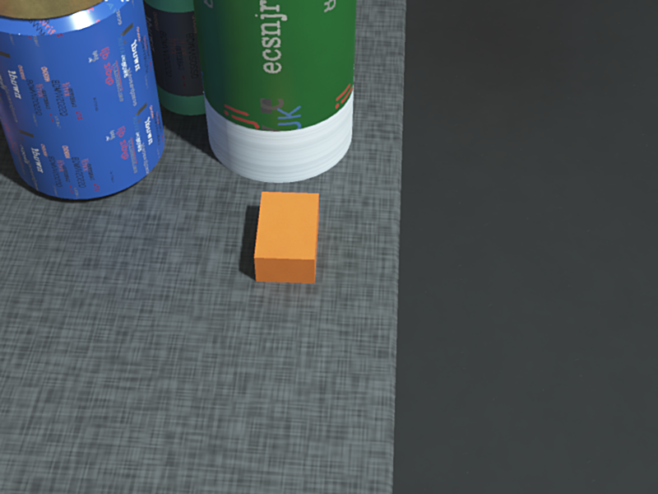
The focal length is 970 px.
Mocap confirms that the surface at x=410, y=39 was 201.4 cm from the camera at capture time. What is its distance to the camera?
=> 201.4 cm
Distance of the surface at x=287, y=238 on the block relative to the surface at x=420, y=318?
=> About 97 cm
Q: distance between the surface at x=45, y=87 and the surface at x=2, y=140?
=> About 13.3 cm
